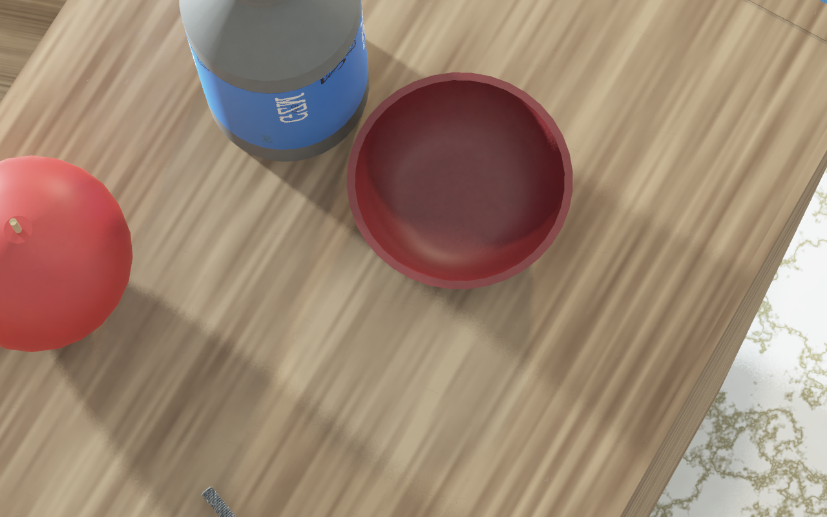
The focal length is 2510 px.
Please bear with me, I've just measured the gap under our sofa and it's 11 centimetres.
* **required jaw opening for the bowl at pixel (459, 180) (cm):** 8.1
